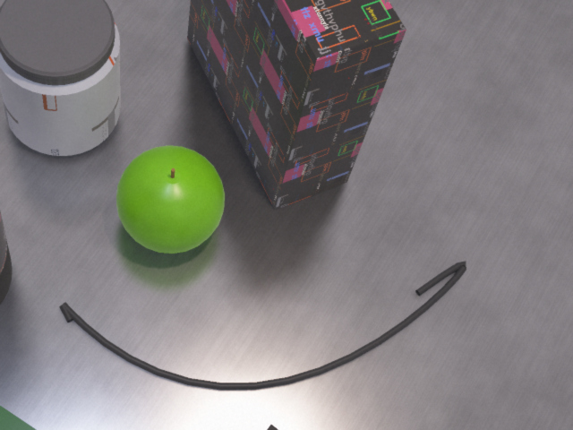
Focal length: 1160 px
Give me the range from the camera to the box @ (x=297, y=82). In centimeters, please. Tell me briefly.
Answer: The distance from the camera to the box @ (x=297, y=82) is 70.6 centimetres.
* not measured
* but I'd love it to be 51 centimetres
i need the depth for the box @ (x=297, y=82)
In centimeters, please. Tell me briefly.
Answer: The depth of the box @ (x=297, y=82) is 70.6 centimetres.
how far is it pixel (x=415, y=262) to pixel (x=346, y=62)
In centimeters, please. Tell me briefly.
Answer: Taking depth into account, pixel (x=415, y=262) and pixel (x=346, y=62) are 21 centimetres apart.
